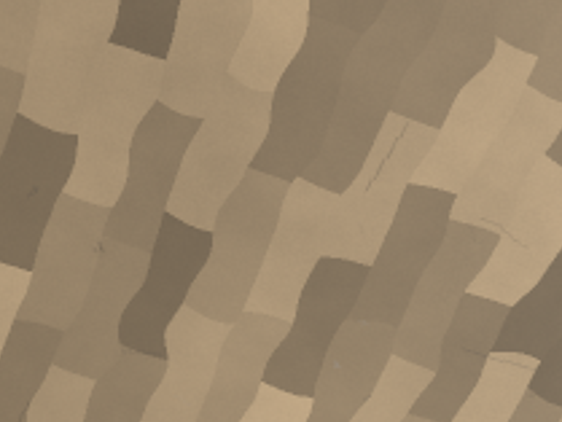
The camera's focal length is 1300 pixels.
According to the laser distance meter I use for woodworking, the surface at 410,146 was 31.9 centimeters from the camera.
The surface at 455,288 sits 34.2 centimeters from the camera.
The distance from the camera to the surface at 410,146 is 31.9 centimeters.
